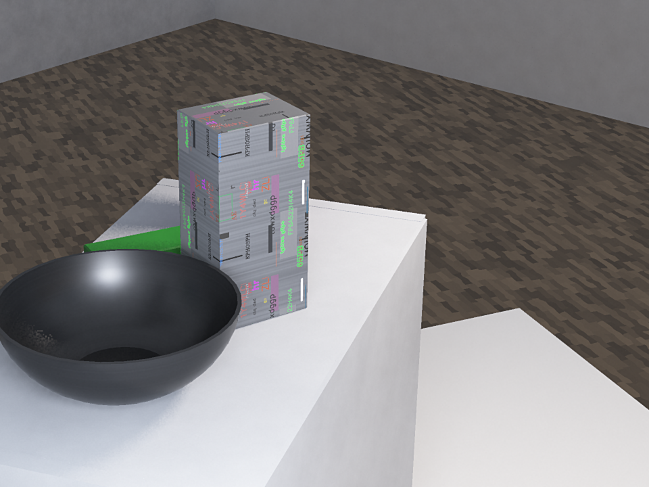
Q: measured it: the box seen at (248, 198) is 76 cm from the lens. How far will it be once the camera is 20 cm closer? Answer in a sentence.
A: Going by the figure you gave, it's 56 cm.
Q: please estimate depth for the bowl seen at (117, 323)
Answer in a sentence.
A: The camera is 77.3 cm from the bowl seen at (117, 323).
